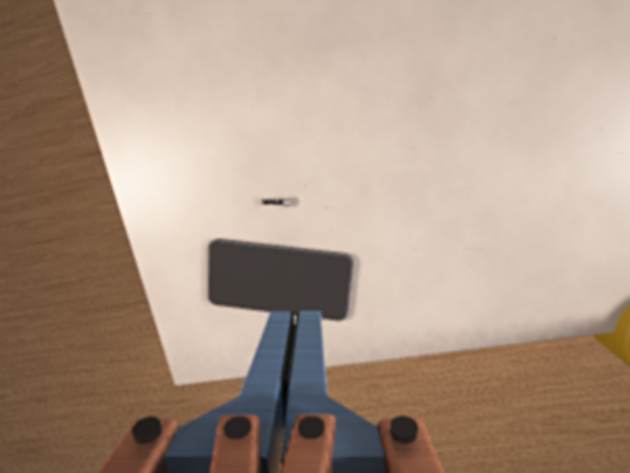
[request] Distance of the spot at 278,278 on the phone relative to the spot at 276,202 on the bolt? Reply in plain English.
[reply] 7.3 cm or so.
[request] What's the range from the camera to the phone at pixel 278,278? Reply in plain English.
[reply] About 40.7 cm from the camera.
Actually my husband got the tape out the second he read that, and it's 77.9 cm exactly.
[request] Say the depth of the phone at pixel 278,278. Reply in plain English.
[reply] Depth: 77.9 cm.
